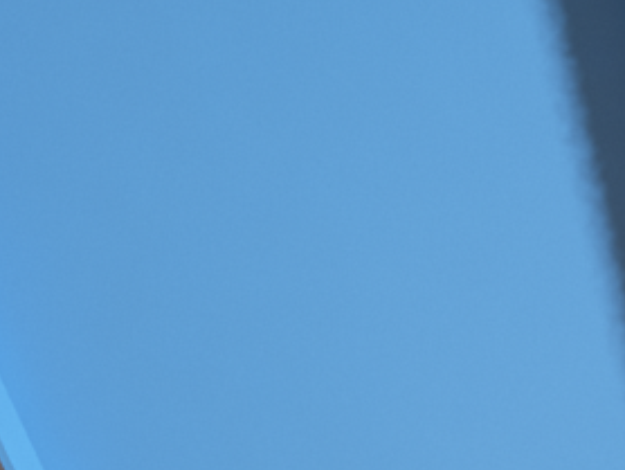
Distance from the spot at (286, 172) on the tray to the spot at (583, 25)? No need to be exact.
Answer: About 8 cm.
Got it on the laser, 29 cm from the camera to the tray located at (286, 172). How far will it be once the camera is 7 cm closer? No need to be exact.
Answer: 22 cm.
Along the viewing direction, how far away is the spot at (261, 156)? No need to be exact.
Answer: About 29 cm.
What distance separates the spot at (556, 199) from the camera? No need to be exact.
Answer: About 29 cm.
